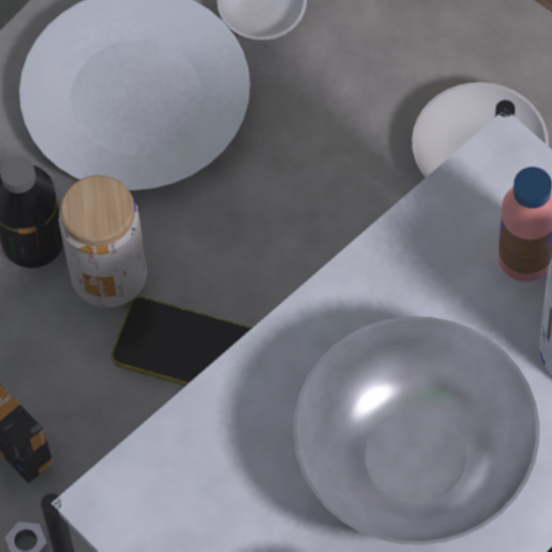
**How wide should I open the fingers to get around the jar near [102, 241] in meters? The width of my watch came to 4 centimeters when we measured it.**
0.07 metres

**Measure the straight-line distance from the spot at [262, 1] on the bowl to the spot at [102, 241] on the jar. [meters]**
0.37 metres

